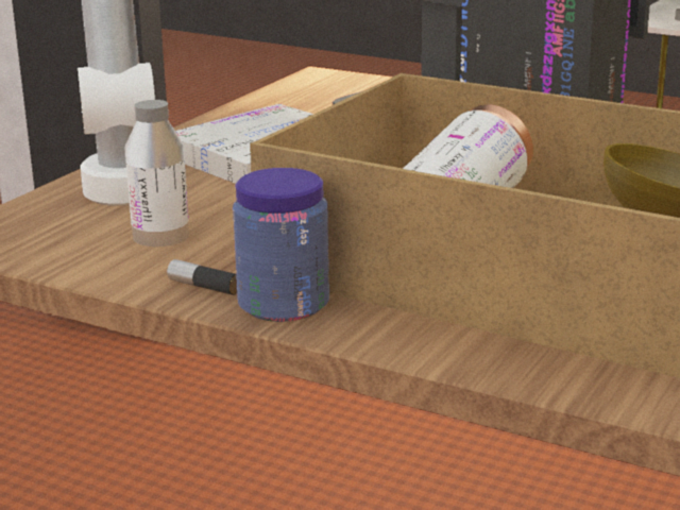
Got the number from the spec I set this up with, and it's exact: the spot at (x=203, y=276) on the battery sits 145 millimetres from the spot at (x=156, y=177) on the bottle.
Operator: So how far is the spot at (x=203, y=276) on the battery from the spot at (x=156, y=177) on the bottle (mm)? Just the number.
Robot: 145
